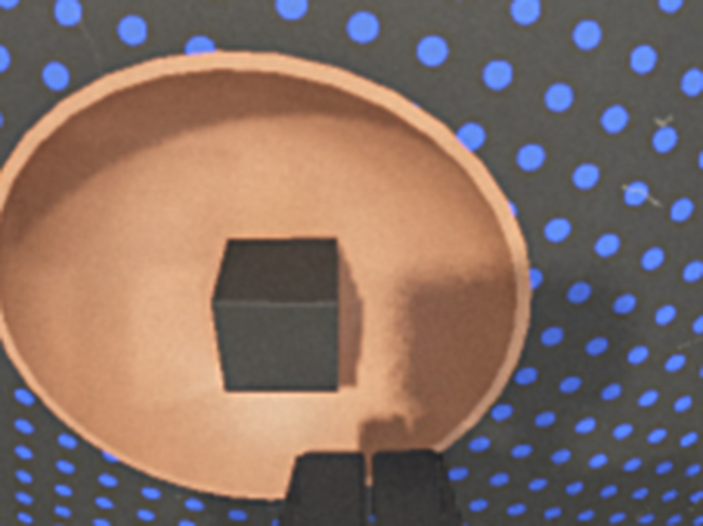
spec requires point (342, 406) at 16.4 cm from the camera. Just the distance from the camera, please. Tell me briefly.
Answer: I'd estimate 18.2 cm.
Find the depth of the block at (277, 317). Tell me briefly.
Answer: Around 14.3 cm.
